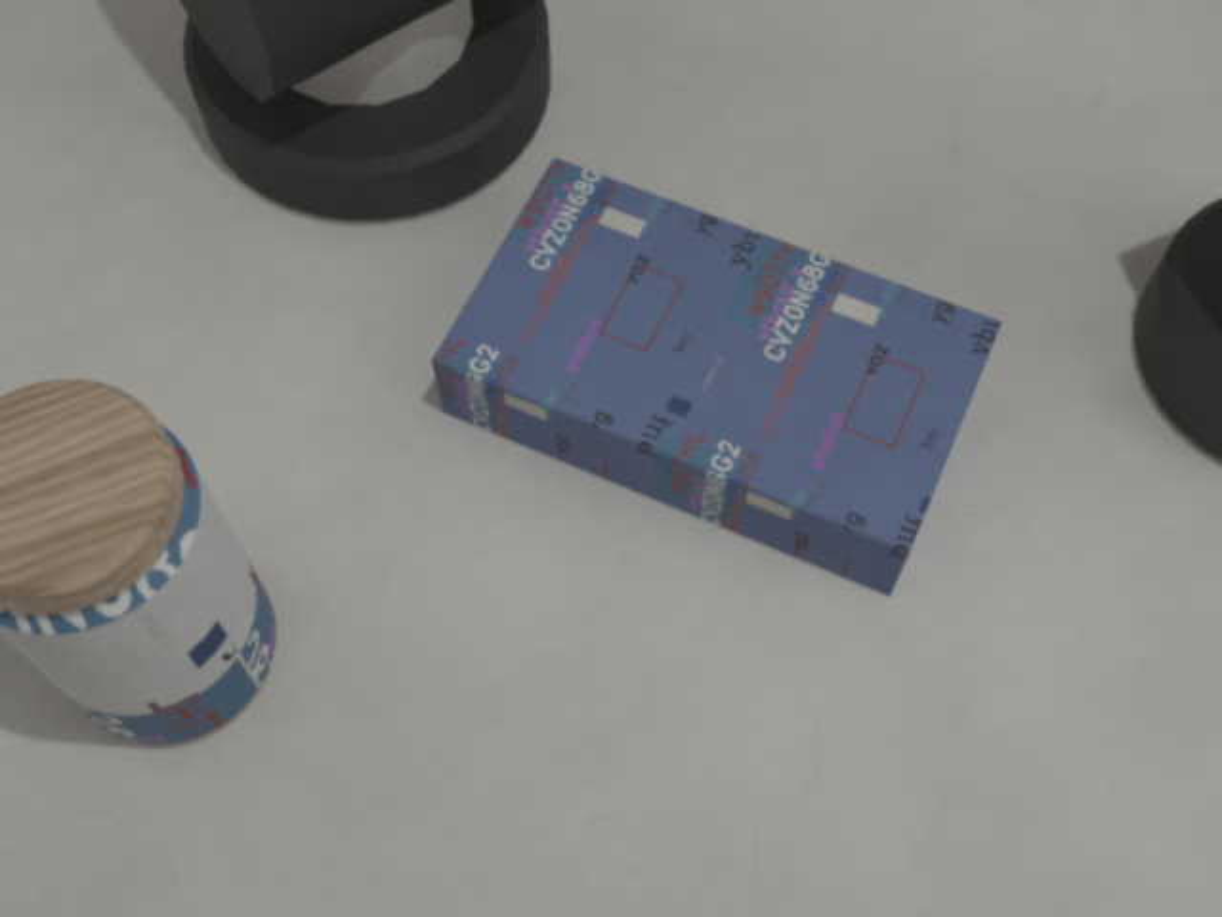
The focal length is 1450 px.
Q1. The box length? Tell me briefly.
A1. 0.166 m end to end.

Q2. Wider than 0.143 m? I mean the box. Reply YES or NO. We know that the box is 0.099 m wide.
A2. NO

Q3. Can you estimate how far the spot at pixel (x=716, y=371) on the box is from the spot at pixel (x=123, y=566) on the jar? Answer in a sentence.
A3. I get 0.204 m.

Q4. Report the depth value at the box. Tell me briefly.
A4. 0.479 m from the camera.

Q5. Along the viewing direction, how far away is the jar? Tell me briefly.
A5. Depth: 0.358 m.

